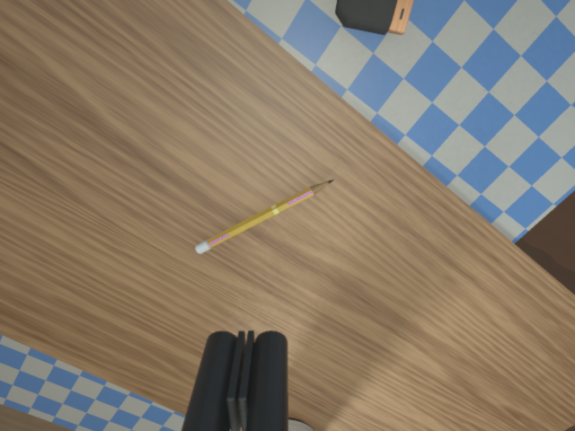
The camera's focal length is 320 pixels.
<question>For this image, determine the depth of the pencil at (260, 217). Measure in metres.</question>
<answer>0.217 meters</answer>
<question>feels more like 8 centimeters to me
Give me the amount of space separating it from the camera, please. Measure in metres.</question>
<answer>0.217 meters</answer>
